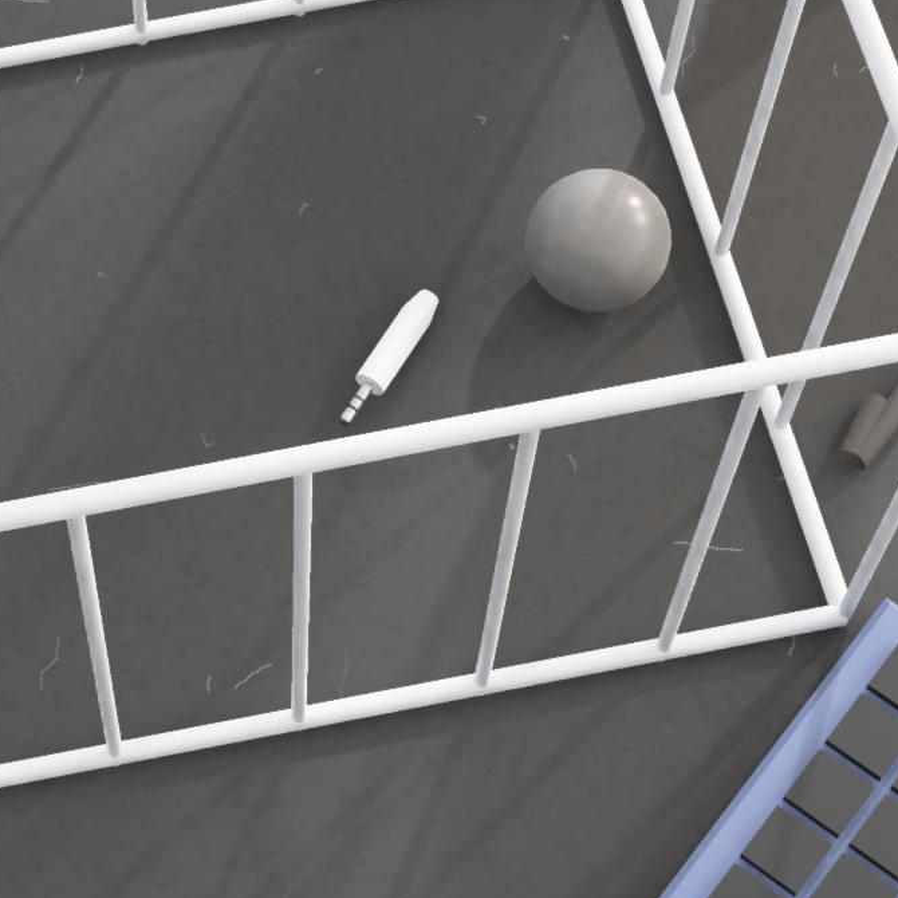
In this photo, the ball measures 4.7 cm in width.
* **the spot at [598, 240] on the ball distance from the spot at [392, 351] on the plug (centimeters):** 7.8
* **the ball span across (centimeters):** 4.7
